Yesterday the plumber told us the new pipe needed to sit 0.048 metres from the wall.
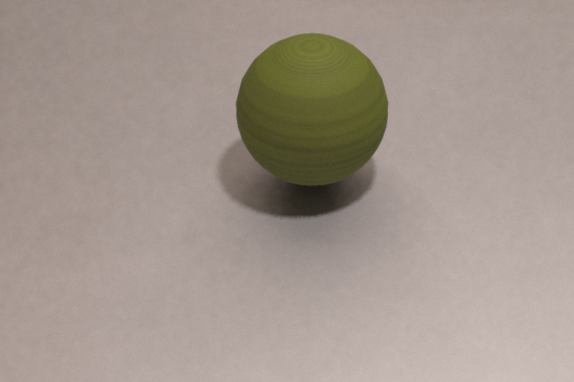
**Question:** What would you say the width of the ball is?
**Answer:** 0.055 metres

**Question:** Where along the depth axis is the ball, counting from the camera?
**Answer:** 0.562 metres

